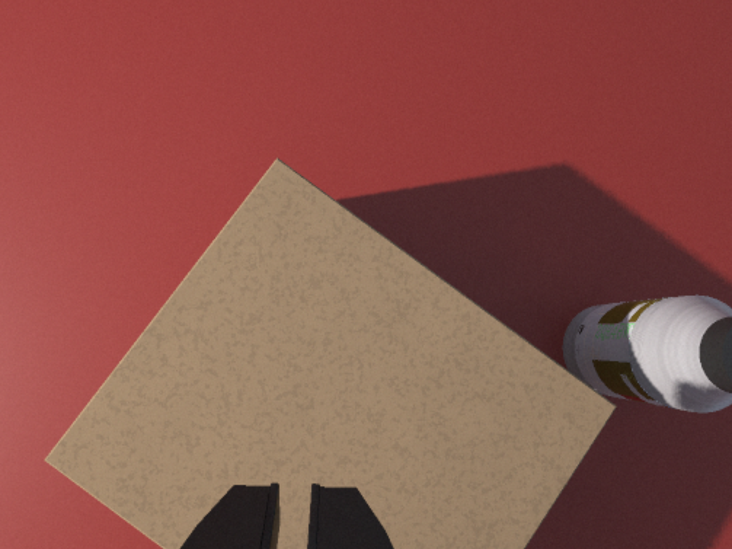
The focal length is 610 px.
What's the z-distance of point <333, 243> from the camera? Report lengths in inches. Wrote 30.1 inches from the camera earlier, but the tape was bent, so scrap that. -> About 9.3 inches.
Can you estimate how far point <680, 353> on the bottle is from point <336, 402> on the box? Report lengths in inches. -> About 5.5 inches.
